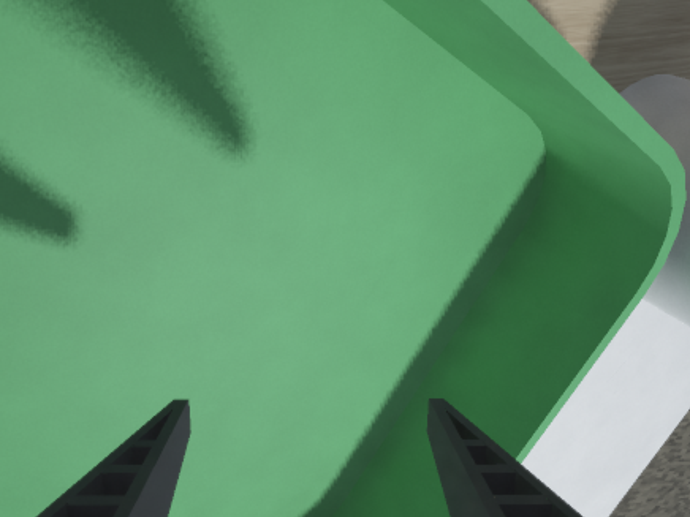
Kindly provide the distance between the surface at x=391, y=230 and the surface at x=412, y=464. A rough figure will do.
Approximately 4 in.
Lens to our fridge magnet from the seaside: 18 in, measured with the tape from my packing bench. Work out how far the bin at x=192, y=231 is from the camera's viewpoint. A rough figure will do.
Approximately 7 in.
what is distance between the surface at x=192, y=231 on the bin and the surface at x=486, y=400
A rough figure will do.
About 6 in, straight-line.
